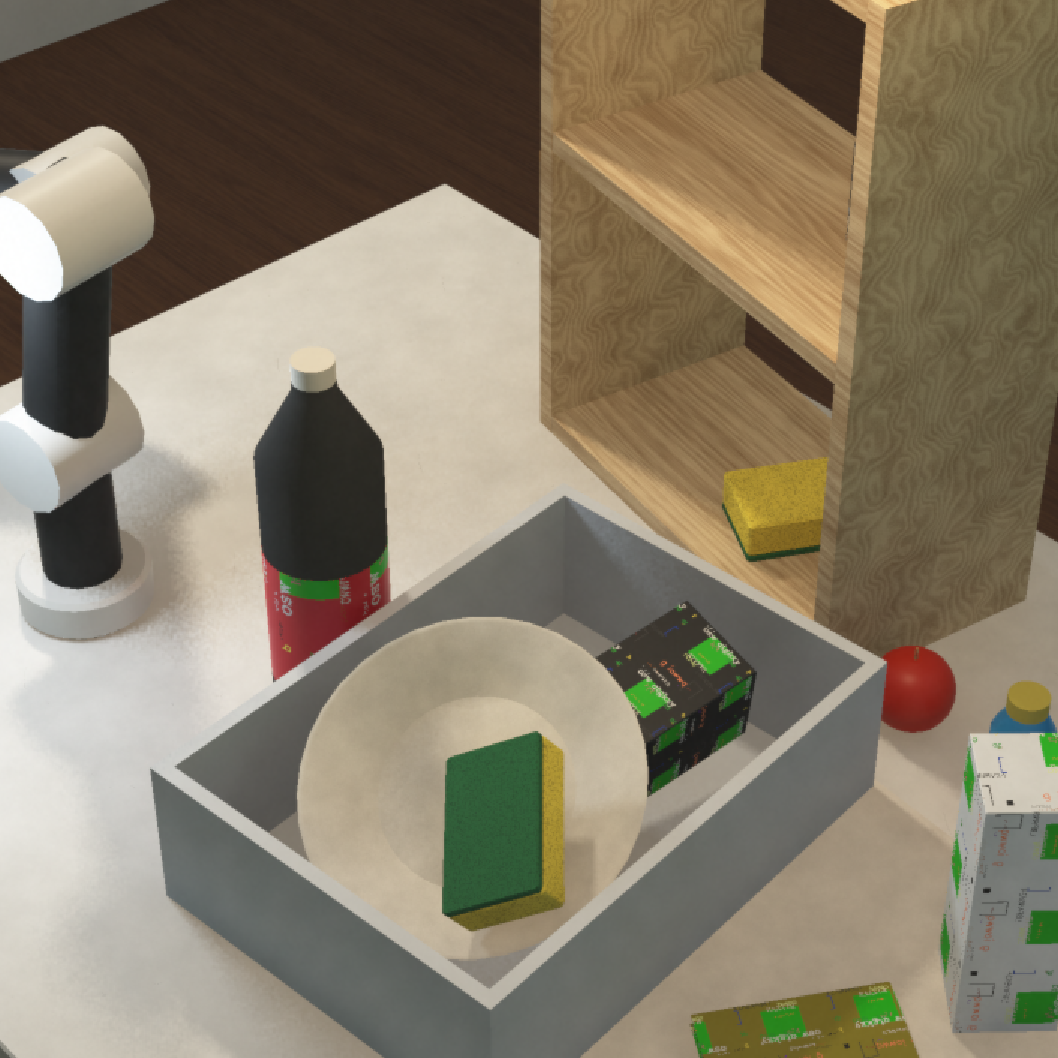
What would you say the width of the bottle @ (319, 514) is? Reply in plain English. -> That'd be about 8 centimetres.
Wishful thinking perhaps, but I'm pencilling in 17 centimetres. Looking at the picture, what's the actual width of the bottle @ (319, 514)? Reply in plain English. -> I'd put it at 8 centimetres.
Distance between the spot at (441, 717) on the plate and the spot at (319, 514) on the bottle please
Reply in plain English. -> 16 centimetres
